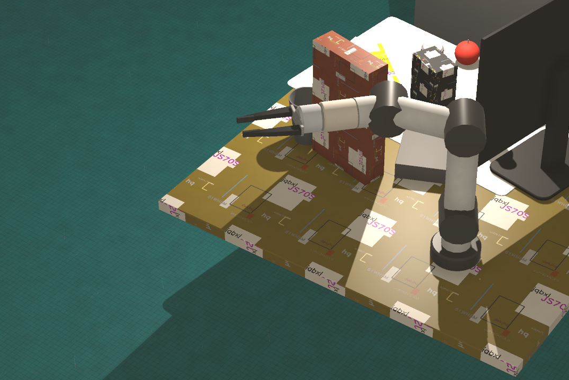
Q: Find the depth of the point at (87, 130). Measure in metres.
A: The point at (87, 130) has a depth from the camera of 4.4 m.
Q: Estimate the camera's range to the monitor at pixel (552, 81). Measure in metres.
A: The monitor at pixel (552, 81) sits 3.1 m from the camera.
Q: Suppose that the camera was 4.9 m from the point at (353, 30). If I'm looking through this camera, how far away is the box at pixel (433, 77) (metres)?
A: Seen from the camera, the box at pixel (433, 77) lies at a depth of 3.3 m.
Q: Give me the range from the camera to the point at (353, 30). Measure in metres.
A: The point at (353, 30) has a depth from the camera of 4.9 m.
